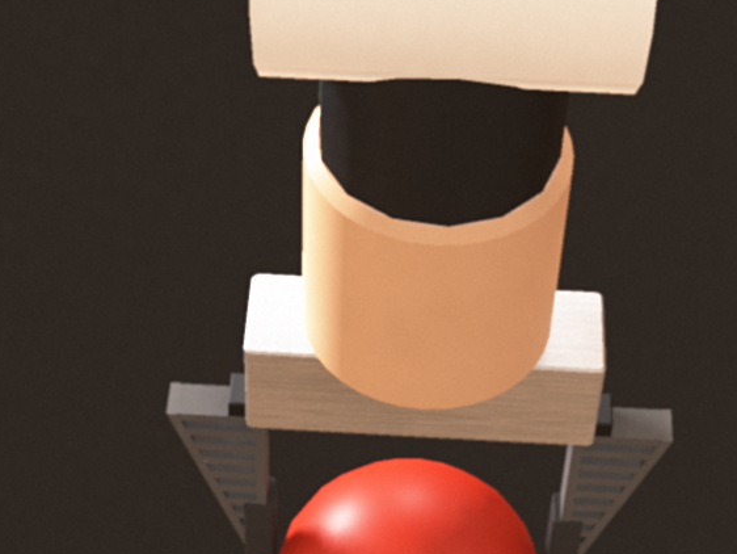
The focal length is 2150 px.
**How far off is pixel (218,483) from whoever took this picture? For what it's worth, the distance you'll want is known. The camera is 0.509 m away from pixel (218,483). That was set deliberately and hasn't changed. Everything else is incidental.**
0.509 m.

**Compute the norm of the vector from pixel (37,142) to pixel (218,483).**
Approx. 0.297 m.

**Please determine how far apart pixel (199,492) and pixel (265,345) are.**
Approx. 0.513 m.

